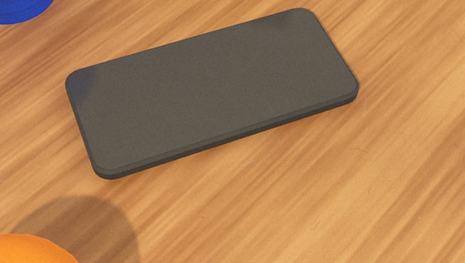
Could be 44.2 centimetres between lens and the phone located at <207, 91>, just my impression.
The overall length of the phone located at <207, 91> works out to 15 centimetres.
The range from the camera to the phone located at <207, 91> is 37.6 centimetres.
